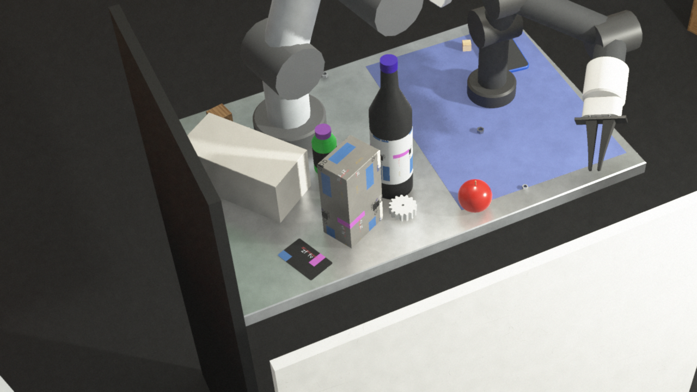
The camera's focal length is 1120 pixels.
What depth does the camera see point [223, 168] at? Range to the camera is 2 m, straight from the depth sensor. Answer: 2 m
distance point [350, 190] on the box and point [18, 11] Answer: Roughly 2.44 m
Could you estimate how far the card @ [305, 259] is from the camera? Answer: Roughly 1.96 m
